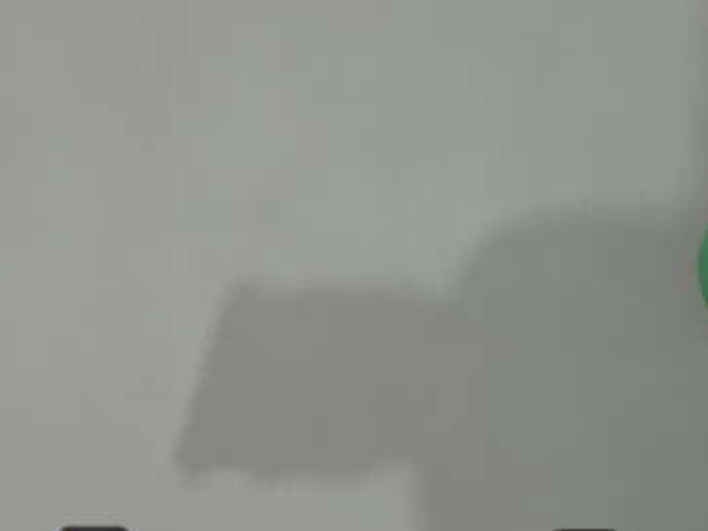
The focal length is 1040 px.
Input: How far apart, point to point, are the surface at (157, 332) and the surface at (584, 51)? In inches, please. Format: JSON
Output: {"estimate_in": 5}
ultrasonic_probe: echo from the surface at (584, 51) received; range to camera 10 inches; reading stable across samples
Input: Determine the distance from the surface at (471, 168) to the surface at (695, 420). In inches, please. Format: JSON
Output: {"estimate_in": 3}
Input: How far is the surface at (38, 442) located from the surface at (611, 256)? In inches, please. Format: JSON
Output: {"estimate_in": 5}
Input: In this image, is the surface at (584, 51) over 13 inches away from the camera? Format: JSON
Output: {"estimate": false}
